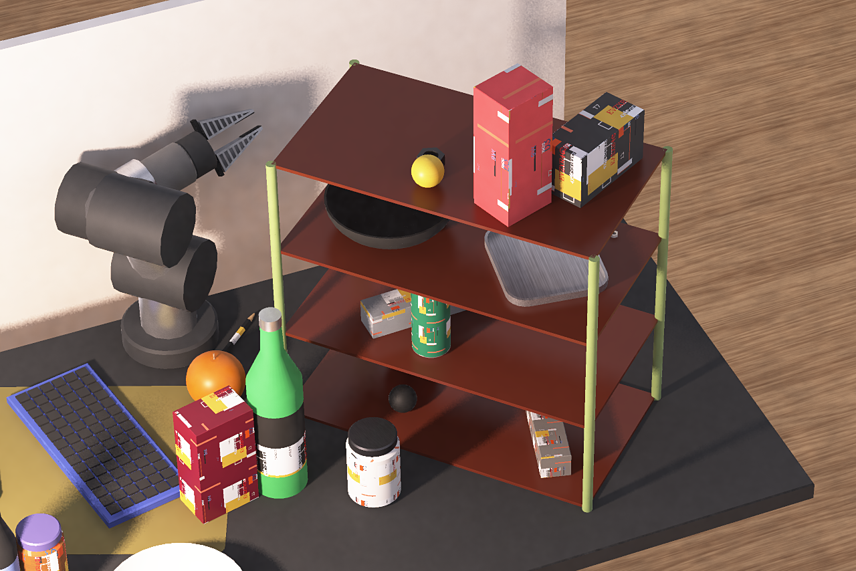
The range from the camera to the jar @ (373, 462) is 4.18 m.
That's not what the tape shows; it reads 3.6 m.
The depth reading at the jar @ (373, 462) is 3.6 m.
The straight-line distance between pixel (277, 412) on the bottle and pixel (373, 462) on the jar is 0.13 m.
